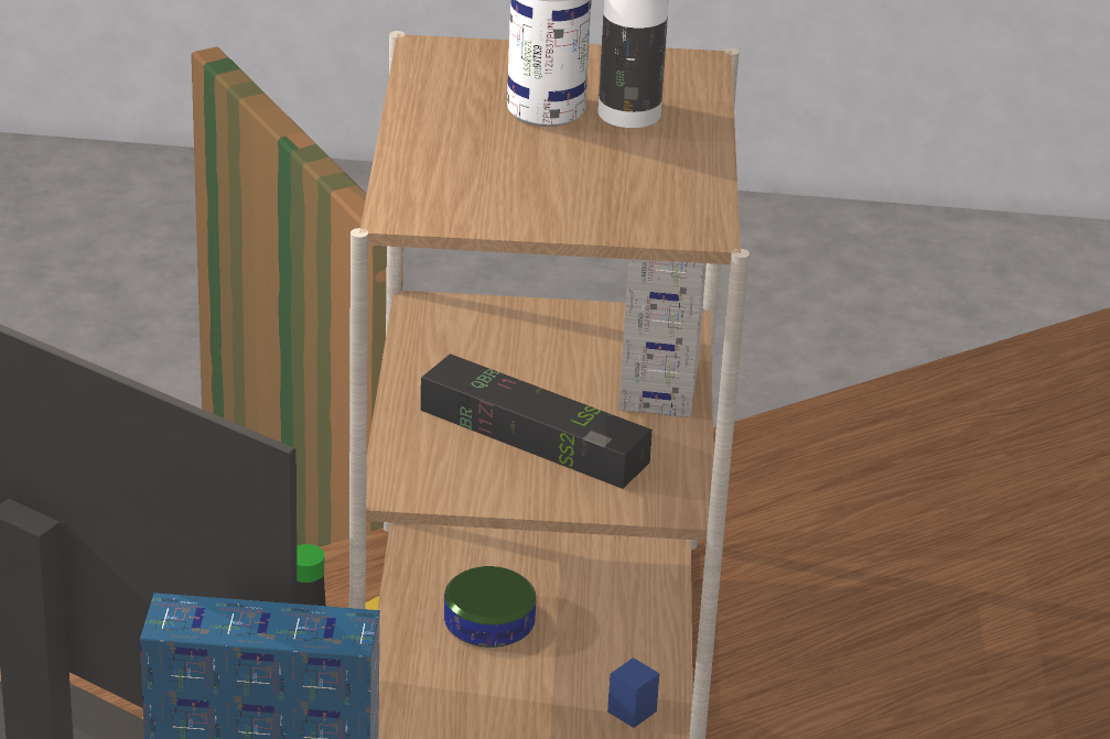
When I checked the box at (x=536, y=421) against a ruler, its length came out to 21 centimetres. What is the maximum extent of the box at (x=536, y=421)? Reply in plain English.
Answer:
The answer is 21 centimetres.
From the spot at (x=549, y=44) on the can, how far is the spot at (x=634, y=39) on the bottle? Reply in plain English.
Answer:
I get 7 centimetres.
